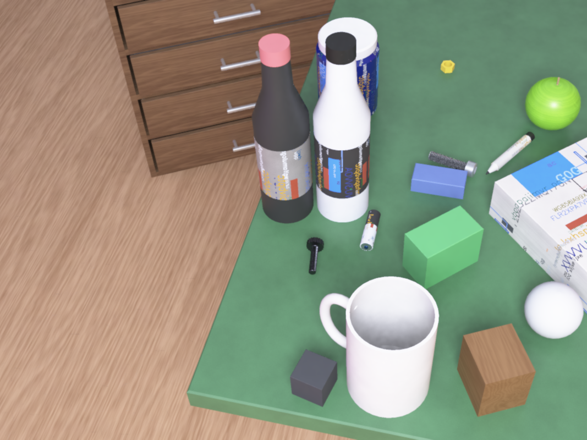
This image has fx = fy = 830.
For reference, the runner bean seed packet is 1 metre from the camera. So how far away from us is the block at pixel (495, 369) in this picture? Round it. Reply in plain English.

The camera is separated from the block at pixel (495, 369) by 0.74 metres.

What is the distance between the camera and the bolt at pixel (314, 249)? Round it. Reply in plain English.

The distance from the camera to the bolt at pixel (314, 249) is 0.9 metres.

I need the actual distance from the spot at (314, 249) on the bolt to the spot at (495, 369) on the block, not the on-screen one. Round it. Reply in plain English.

As the crow flies, the spot at (314, 249) on the bolt to the spot at (495, 369) on the block is 0.25 metres.

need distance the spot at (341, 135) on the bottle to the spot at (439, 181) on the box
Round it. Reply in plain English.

Taking depth into account, the spot at (341, 135) on the bottle and the spot at (439, 181) on the box are 0.17 metres apart.

